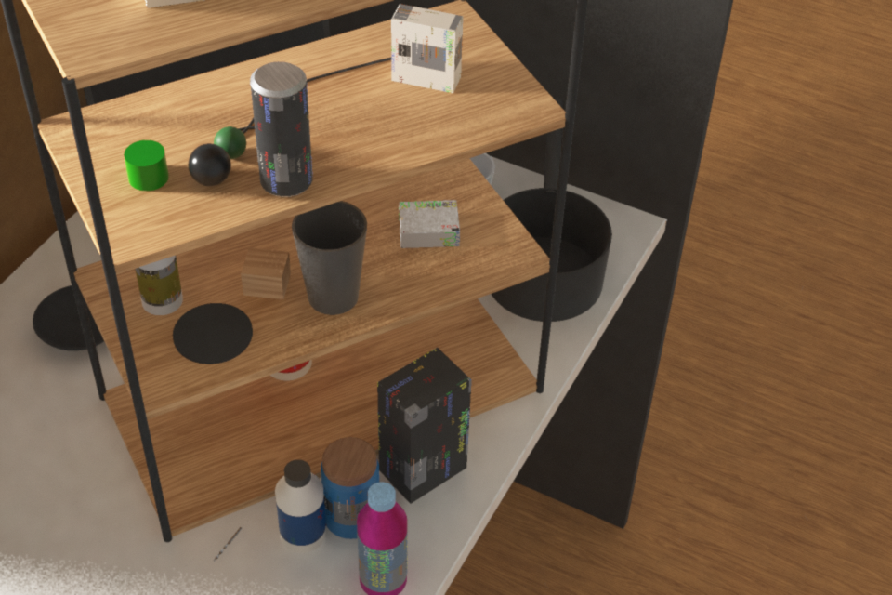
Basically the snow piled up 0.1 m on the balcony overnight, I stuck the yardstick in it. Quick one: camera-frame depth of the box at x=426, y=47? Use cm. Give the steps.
True size ~ 7.7 cm
Opposite edges: (391, 41), (461, 55)
Size in pixels = sqrt((461 - 391)**2 + (55 - 41)**2) = 71 px
Focal length ~ 1400 px
Distance from the camera = focal length * true size / size in pixels = 1400 * 7.7 / 71 = 151.8 cm
